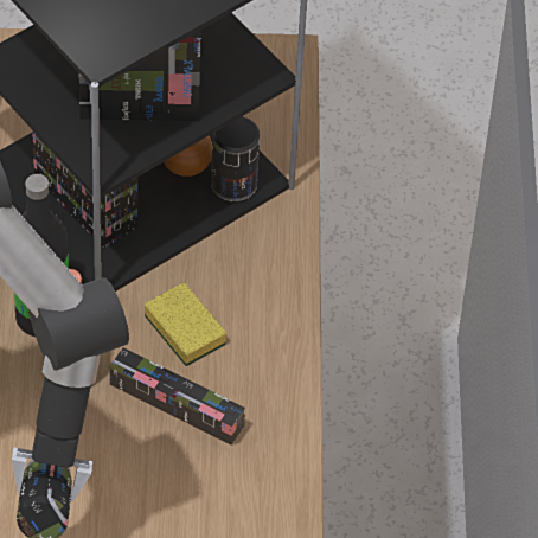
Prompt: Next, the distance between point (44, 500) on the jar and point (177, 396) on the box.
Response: 39 centimeters or so.

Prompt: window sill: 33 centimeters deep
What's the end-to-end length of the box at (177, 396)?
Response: close to 20 centimeters

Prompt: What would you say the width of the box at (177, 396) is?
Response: The box at (177, 396): about 5 centimeters.

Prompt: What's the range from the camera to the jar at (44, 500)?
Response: Somewhere near 373 centimeters.

